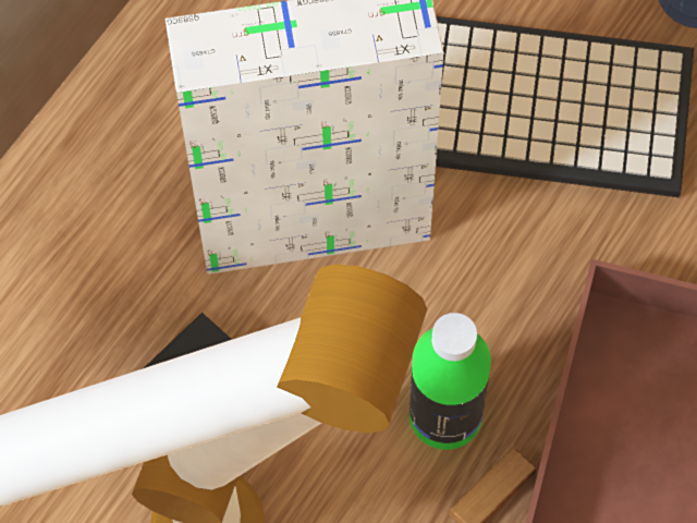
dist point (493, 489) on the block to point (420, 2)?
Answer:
~14.8 inches.
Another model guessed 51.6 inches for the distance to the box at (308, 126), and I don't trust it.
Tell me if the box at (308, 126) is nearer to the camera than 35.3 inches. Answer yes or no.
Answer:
No.
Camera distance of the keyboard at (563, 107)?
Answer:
~65.3 inches.
